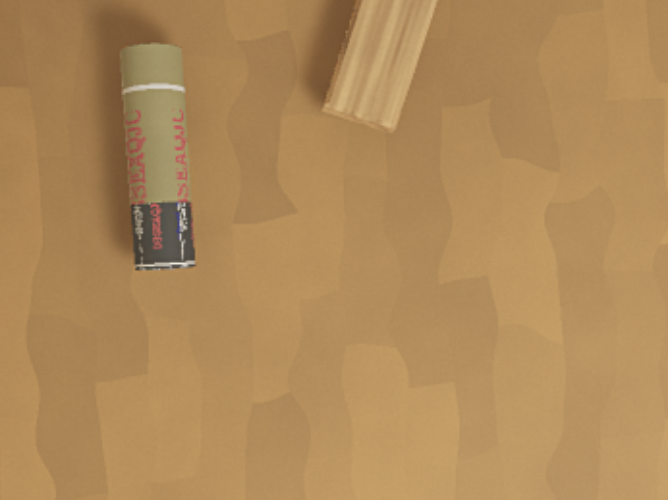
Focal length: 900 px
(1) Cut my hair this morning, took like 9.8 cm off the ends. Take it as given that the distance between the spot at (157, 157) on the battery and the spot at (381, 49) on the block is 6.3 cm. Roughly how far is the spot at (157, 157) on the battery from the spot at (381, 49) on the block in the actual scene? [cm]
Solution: 6.3
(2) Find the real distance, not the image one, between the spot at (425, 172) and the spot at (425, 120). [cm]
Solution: 1.4
